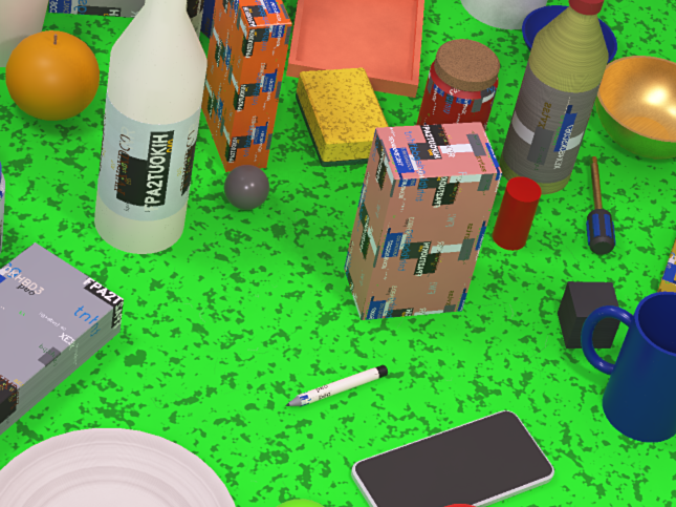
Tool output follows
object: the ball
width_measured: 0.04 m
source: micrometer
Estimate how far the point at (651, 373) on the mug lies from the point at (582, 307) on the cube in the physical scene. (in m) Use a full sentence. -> The distance from the point at (582, 307) on the cube to the point at (651, 373) on the mug is 0.12 m.
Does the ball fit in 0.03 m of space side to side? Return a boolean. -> false
